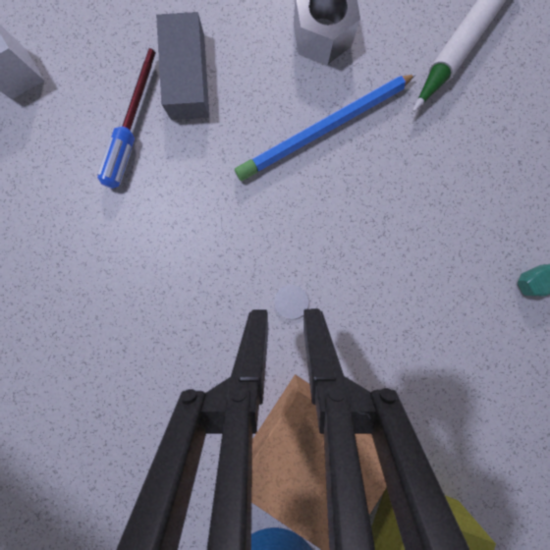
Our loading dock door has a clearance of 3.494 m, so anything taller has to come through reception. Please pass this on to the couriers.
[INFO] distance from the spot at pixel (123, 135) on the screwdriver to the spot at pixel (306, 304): 0.164 m
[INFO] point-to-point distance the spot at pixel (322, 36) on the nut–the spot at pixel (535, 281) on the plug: 0.207 m
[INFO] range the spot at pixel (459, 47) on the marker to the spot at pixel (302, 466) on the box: 0.277 m
